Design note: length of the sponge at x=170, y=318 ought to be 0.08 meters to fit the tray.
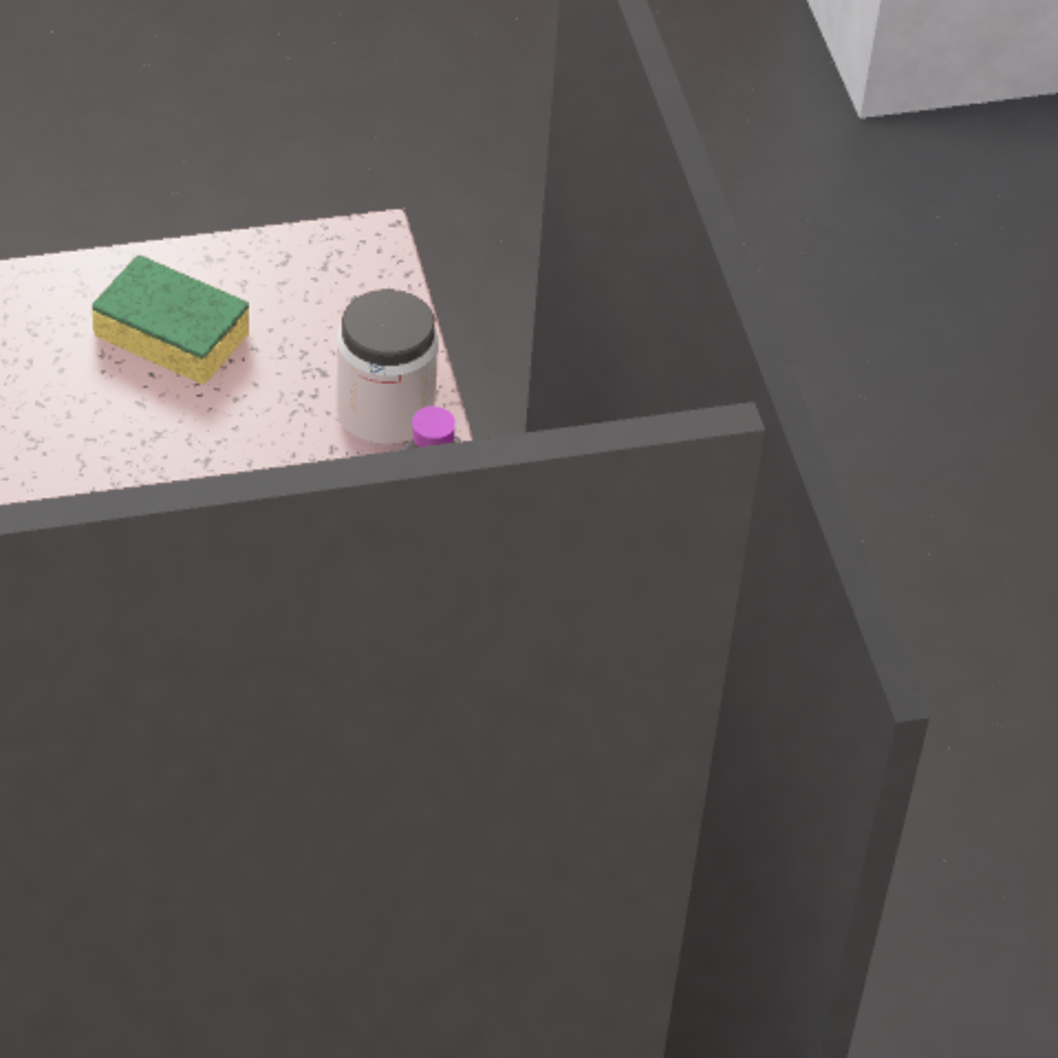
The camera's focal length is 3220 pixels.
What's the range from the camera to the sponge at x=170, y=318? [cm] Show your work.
Physical span ≈ 11.1 cm
Opposite edges: (105, 289), (234, 347)
Span in pixels = √((234 − 105)² + (347 − 289)²) = 141 px
Depth = focal length × physical span / span in pixels = 3220 × 11.1 / 141 = 253.5 cm
